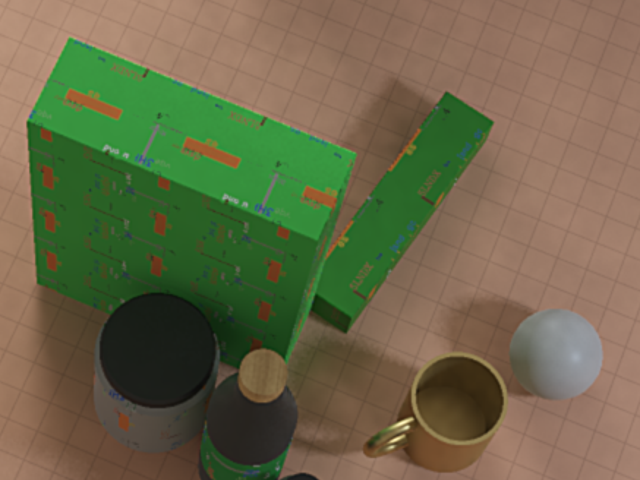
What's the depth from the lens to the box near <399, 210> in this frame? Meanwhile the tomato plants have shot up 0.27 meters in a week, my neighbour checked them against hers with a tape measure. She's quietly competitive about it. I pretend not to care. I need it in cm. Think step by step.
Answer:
Physical size ≈ 4.5 cm
Opposite edges: (371, 193), (421, 229)
Size in pixels = √((421 − 371)² + (229 − 193)²) = 62 px
Focal length ≈ 2170 px
Distance = focal length × physical size ÷ size in pixels = 2170 × 4.5 ÷ 62 = 157.5 cm
